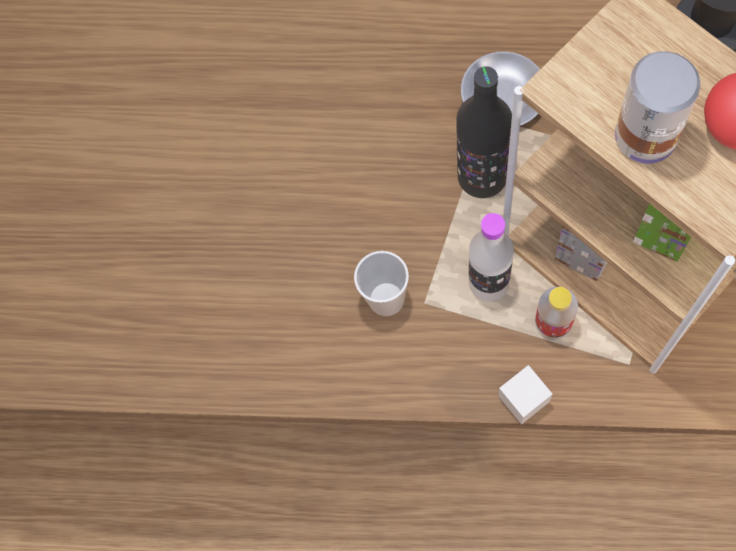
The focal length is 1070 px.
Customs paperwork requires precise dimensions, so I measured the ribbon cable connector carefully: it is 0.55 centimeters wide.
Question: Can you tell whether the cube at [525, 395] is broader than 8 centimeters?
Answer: No

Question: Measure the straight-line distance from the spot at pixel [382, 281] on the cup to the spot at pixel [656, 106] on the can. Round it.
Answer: About 65 centimeters

